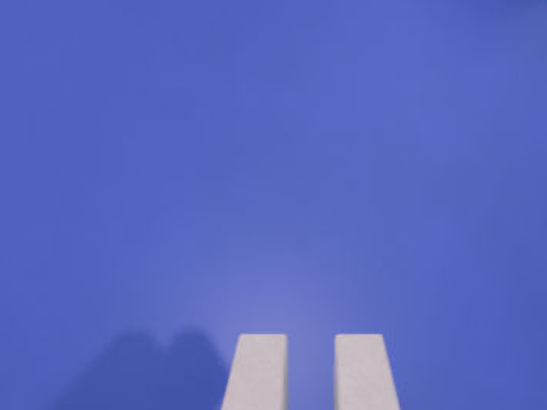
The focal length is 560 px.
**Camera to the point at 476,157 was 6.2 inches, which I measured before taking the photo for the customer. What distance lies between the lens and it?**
6.2 inches

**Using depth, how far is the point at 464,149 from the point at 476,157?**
0.2 inches

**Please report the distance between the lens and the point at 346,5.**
6.1 inches

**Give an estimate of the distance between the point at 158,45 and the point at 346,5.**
2.1 inches

